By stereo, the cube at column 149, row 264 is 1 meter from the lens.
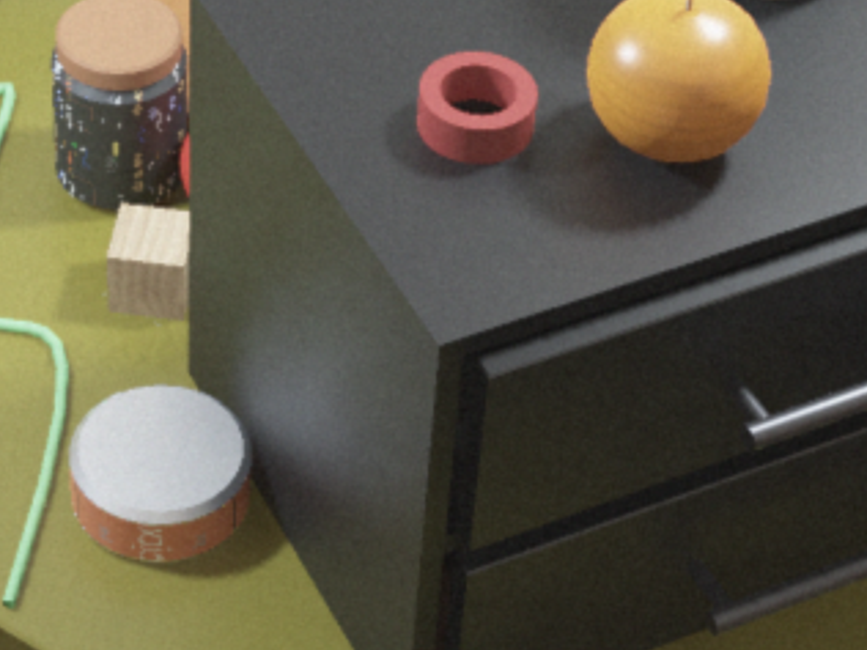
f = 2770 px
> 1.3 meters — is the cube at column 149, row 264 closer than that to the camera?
yes
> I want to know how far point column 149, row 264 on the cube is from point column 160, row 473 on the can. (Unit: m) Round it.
about 0.1 meters
